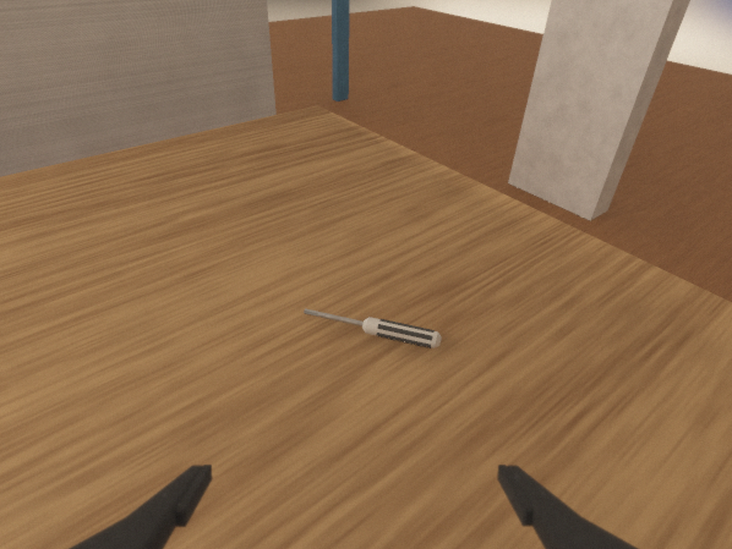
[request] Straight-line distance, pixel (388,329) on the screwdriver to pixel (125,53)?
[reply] Close to 52.6 cm.
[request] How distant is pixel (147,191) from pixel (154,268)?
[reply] Roughly 12.6 cm in a straight line.
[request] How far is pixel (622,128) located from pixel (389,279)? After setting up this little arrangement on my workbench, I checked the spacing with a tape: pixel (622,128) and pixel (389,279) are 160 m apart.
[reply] I think there's been a mix-up: it looks like 161.6 cm, not 160 m.
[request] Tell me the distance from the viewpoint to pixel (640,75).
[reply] I'd estimate 152.4 cm.
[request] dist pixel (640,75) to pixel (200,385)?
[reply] My estimate is 173.2 cm.
